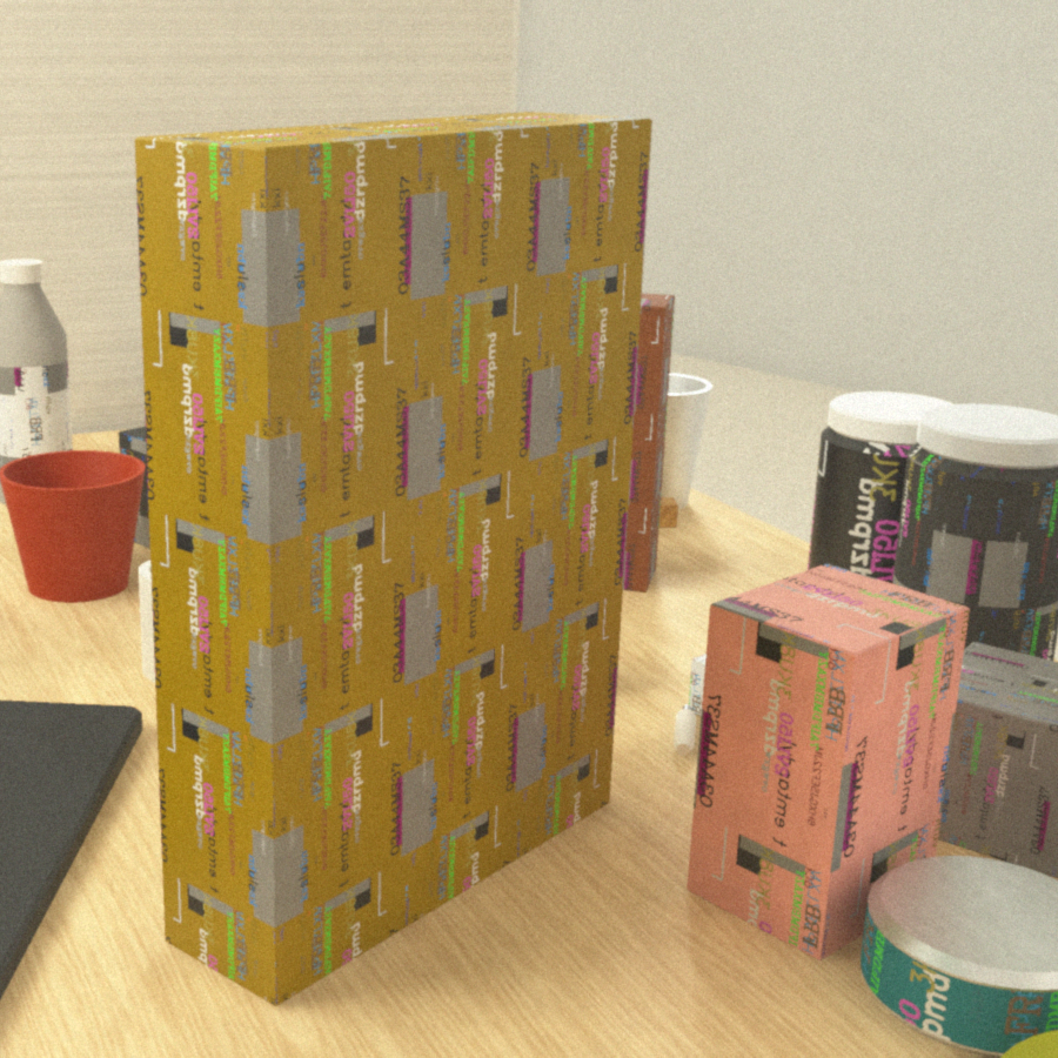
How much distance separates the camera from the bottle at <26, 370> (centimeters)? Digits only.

110

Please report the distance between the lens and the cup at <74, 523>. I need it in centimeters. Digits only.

92.3

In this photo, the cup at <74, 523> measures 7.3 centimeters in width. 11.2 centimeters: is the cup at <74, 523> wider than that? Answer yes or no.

no

